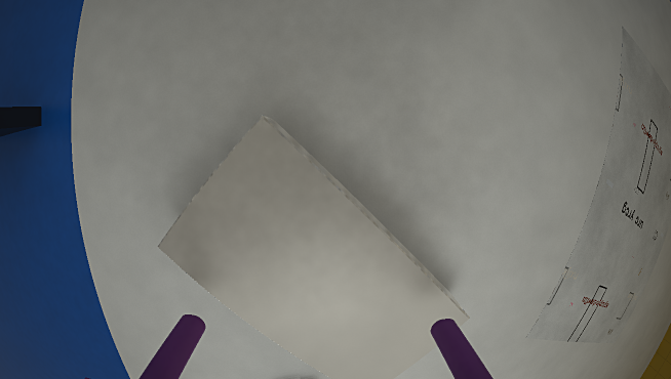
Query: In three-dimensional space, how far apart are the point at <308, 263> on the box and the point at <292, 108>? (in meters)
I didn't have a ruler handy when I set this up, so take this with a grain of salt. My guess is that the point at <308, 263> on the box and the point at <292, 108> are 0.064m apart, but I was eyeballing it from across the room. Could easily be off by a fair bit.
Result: Around 0.078m.
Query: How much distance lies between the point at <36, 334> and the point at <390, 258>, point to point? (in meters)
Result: Around 2.306m.
